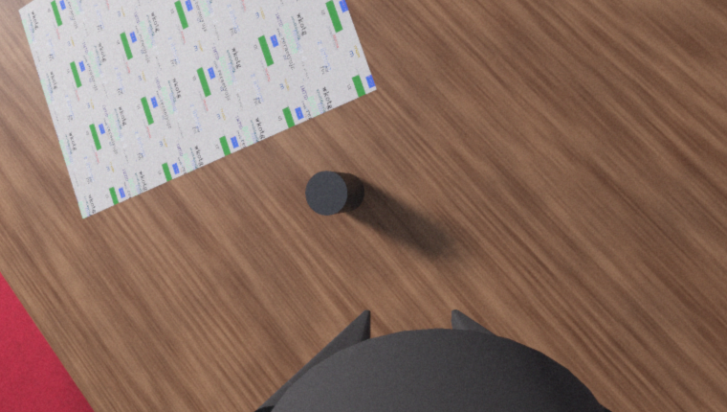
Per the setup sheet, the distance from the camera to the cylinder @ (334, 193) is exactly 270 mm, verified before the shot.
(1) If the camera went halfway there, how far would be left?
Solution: 135 mm
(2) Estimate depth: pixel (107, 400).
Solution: roughly 383 mm
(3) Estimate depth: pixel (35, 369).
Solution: roughly 1492 mm
